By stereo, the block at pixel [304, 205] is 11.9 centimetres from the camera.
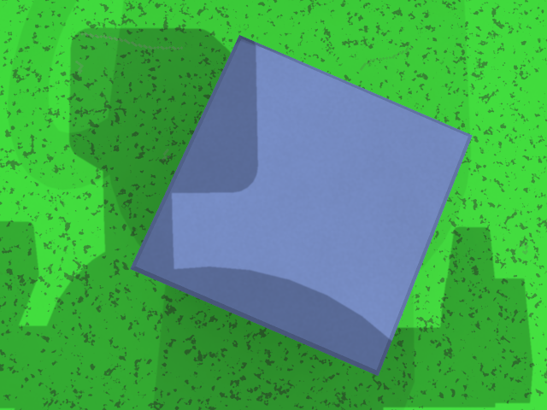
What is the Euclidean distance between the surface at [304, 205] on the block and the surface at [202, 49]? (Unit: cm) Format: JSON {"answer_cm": 7.4}
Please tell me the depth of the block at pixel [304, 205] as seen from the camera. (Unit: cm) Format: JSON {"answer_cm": 11.9}
